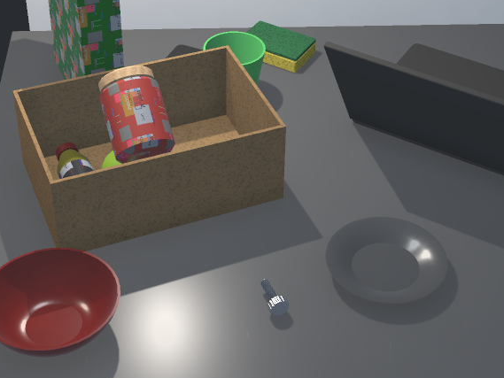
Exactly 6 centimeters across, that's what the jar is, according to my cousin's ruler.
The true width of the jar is 6 centimeters.
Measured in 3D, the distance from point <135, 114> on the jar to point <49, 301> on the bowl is 20 centimeters.
